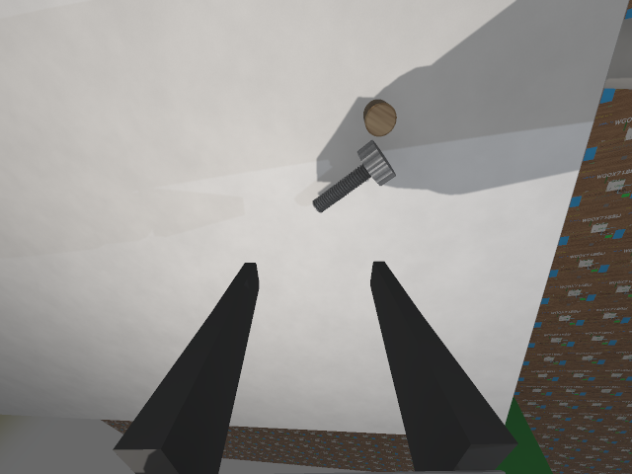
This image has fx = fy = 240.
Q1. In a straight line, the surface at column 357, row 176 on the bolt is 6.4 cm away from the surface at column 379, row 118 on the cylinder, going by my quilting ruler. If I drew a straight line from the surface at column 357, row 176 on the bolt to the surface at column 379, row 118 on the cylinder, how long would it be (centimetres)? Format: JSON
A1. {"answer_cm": 6.4}

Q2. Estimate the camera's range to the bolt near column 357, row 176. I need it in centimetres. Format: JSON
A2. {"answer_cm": 25.8}

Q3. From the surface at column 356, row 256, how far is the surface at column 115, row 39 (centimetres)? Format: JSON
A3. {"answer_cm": 36.7}

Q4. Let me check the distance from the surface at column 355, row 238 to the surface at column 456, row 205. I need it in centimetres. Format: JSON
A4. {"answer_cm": 13.1}

